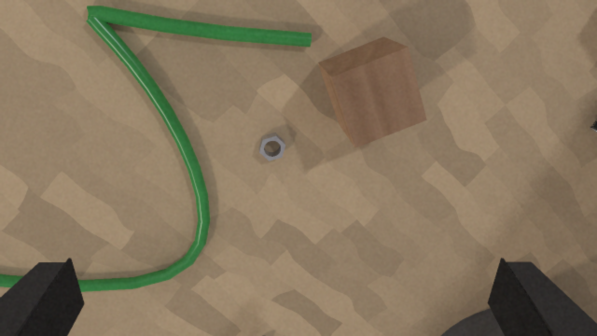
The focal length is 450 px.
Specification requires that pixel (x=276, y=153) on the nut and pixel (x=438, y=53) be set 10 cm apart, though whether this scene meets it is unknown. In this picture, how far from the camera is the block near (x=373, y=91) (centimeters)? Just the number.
15.5
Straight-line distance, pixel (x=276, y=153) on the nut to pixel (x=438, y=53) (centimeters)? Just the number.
7.7
